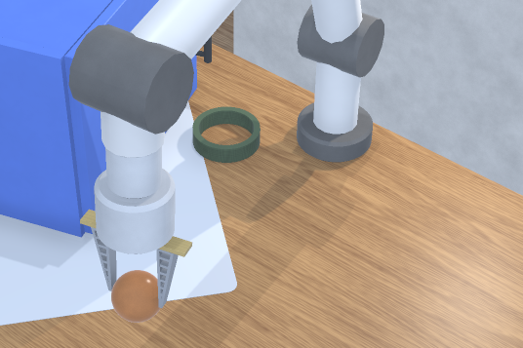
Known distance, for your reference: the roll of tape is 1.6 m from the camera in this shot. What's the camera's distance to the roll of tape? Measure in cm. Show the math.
Depth = 160.0 cm, as given
No estimate is needed, so the answer is 160.0 cm.
